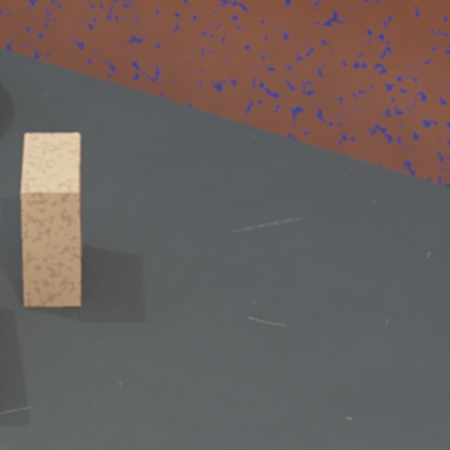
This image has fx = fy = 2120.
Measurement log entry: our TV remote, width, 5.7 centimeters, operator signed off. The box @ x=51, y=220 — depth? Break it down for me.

Real size ≈ 2.9 cm
Endpoints: (22, 220), (80, 220)
Size in the image = 80 - 22 = 58 px
Depth = focal length · real size / size in the image = 2120 · 2.9 / 58 = 106.0 cm
